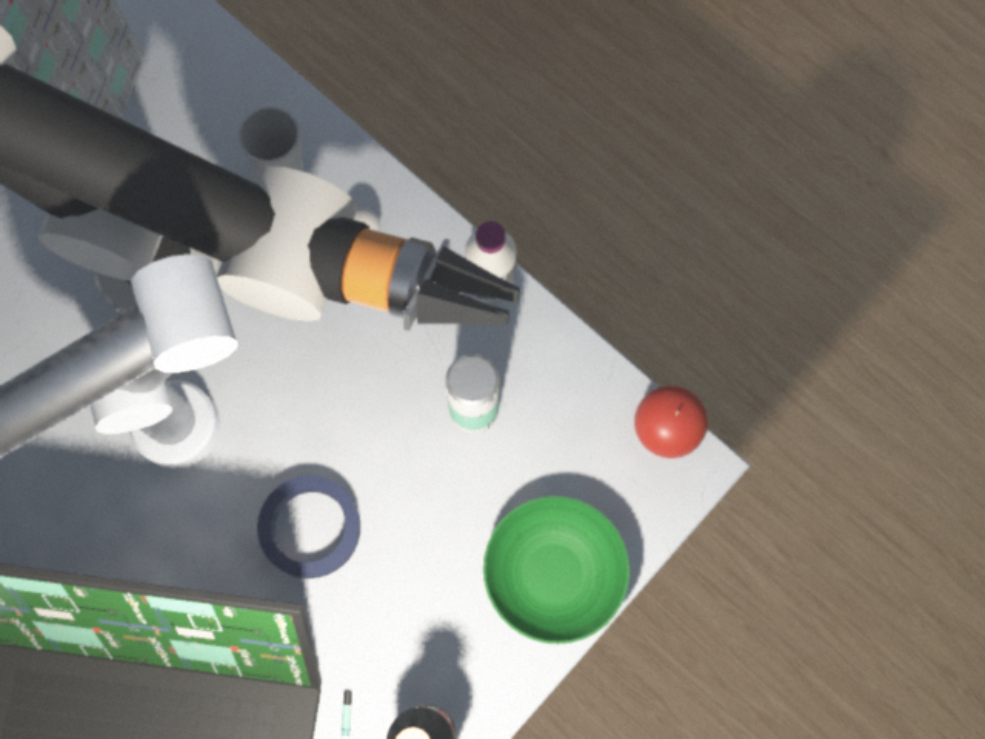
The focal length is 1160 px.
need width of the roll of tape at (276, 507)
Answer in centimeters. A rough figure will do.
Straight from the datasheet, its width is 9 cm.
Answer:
9
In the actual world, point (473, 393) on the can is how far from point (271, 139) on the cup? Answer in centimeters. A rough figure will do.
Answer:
35
